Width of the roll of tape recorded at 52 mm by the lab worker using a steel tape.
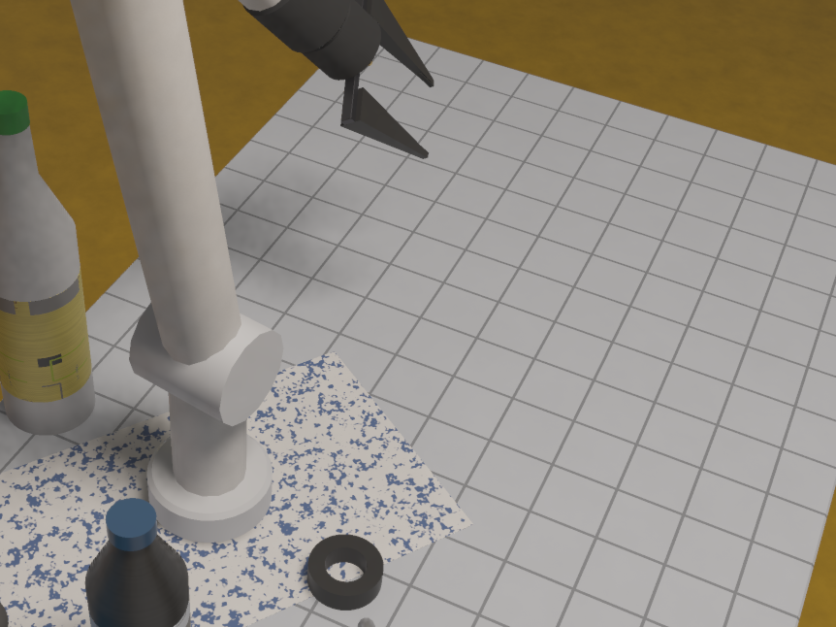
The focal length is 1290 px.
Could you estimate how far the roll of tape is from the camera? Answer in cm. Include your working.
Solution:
Real span = 5.2 cm, as given
Opposite edges: (307, 572), (382, 572)
Apparent span = 382 - 307 = 75 px
Depth = focal length * real span / apparent span = 1290 * 5.2 / 75 = 89.4 cm
